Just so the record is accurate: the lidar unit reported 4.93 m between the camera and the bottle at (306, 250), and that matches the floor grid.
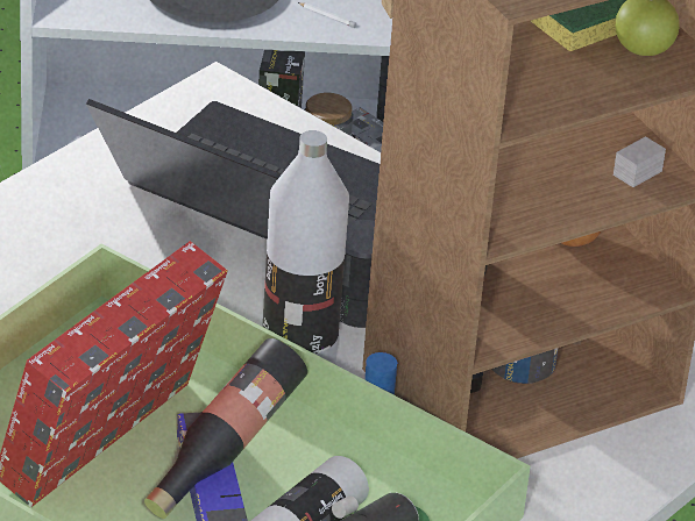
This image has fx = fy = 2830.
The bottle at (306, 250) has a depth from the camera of 4.93 m.
